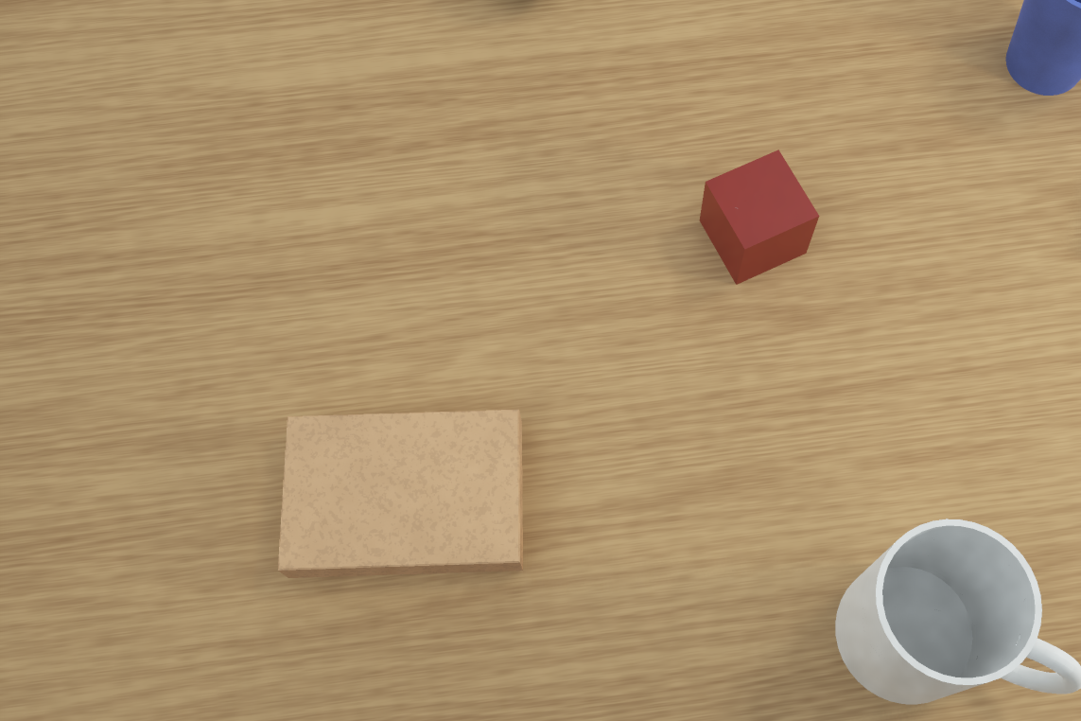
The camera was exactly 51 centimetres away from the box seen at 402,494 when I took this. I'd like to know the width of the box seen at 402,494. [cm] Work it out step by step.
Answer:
Depth = 51.0 cm (as stated)
Endpoints: (397, 414), (402, 573)
Span in pixels = √((402 - 397)² + (573 - 414)²) = 159 px
Focal length ≈ 1180 px
True span = depth × span in pixels / focal length = 51.0 × 159 / 1180 = 6.9 cm
